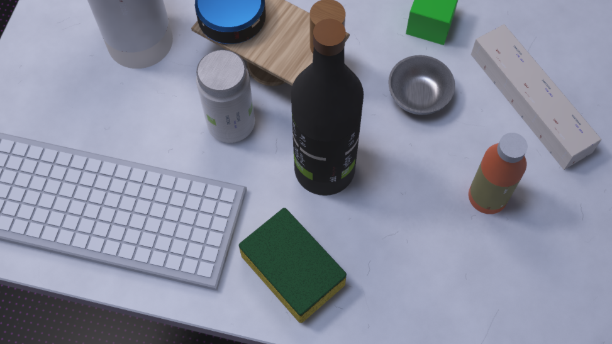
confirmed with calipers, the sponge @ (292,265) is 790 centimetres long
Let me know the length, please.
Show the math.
790 centimetres can't be right, so I'll go by the picture.
Distance ≈ 93.1 cm
Edge pixels: (260, 226), (325, 301)
Size in the image = √((325 − 260)² + (301 − 226)²) = 99 px
Focal length ≈ 820 px
Physical size = distance × size in the image ÷ focal length = 93.1 × 99 ÷ 820 = 11.2 cm
